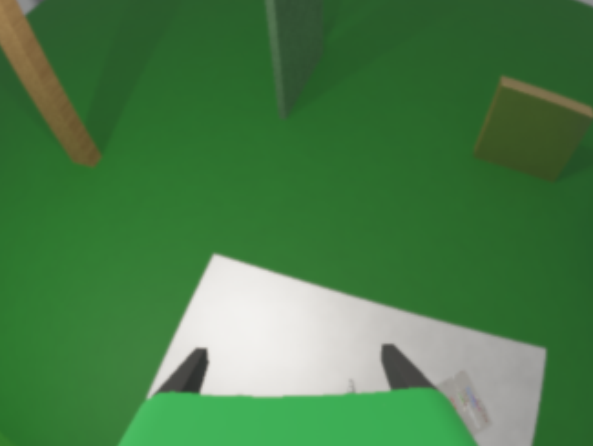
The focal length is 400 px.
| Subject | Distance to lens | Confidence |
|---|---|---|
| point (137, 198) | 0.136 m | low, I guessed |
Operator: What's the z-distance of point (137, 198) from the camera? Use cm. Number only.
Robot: 183.1
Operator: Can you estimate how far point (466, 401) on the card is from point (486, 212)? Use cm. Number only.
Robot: 141.8
